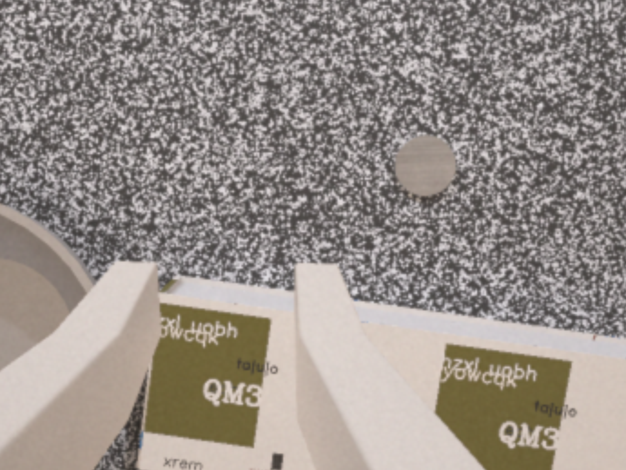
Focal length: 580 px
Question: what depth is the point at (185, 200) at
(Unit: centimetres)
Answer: 20.6cm

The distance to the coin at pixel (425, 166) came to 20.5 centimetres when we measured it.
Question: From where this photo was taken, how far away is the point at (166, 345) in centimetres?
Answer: 18.3cm

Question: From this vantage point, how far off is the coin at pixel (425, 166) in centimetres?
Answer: 20.5cm

